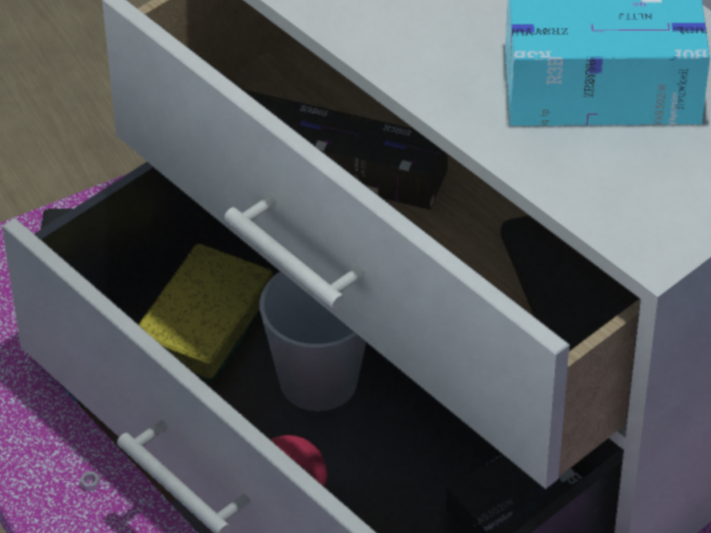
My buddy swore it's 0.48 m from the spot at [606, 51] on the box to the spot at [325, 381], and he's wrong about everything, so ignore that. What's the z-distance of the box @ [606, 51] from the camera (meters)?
About 1.72 m.

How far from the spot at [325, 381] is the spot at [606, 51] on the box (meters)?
About 0.38 m.

